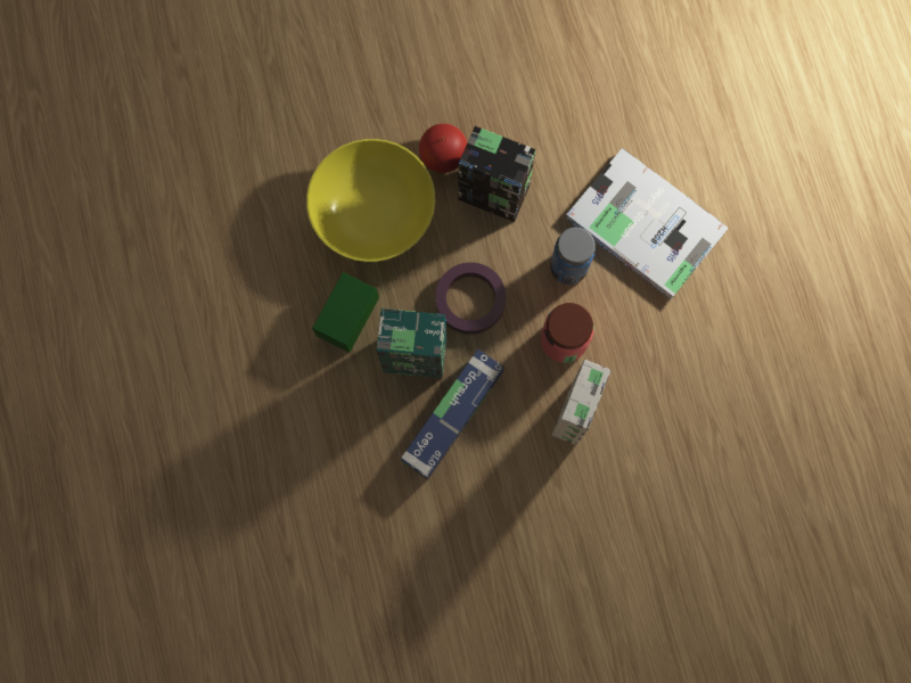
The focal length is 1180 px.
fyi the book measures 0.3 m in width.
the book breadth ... 0.3 m
